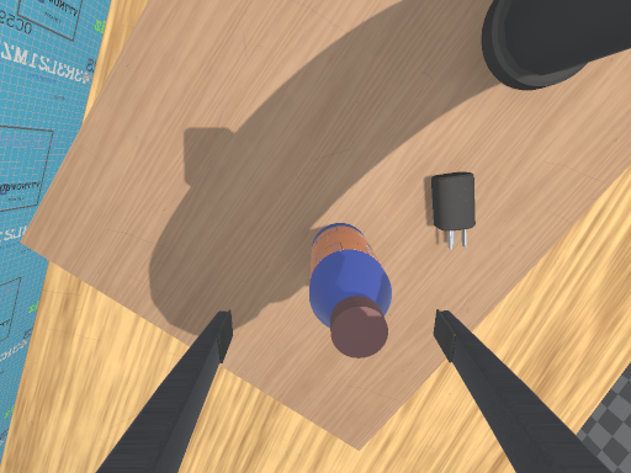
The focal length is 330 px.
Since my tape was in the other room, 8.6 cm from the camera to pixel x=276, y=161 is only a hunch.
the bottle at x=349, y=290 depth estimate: 18.7 cm
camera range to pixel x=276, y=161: 29.9 cm
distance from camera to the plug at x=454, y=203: 27.5 cm
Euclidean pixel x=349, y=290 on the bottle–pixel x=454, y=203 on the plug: 14.4 cm
